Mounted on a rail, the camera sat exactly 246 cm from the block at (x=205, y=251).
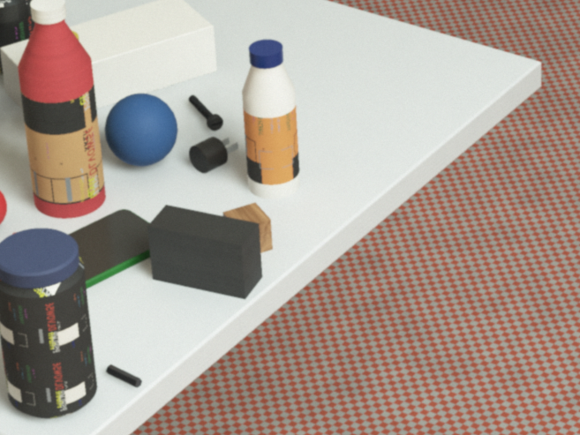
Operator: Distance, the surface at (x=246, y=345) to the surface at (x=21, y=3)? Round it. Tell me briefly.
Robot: 109 cm
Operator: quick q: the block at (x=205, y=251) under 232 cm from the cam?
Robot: no
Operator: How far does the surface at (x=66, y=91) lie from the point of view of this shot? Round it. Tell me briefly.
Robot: 253 cm.
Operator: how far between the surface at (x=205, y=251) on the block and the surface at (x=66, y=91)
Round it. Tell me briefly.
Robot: I get 22 cm.
